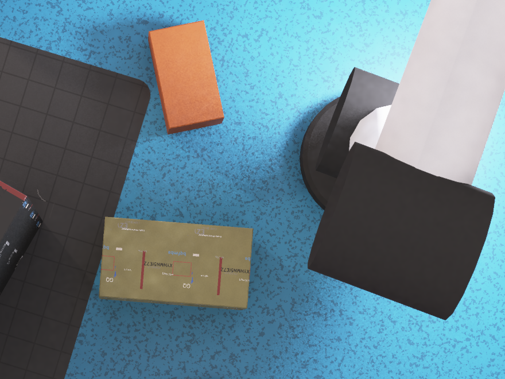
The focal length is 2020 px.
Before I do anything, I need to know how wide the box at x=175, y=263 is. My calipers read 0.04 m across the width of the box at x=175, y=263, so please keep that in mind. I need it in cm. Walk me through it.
Physical span = 4.0 cm (given)
So the width is 4.0 cm.
